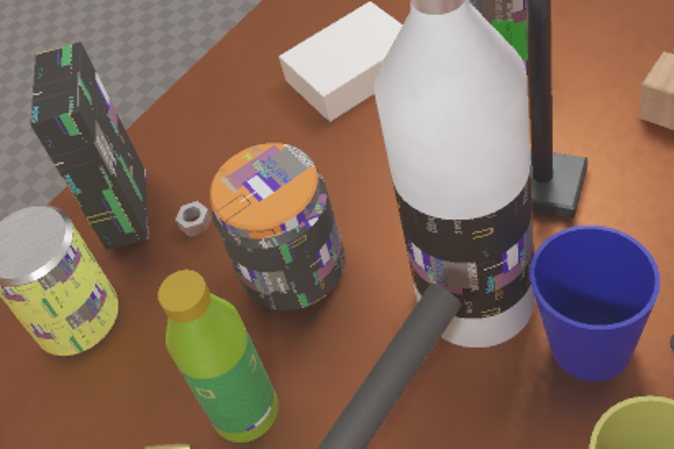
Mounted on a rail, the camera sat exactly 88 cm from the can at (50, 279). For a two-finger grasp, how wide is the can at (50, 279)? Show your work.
Depth = 88.0 cm (given)
Edge pixels: (9, 308), (91, 253)
Span in the image = sqrt((91 - 9)^2 + (308 - 253)^2) = 99 px
Focal length: about 910 px
Real span = depth * span in the image / focal length = 88.0 * 99 / 910 = 9.6 cm
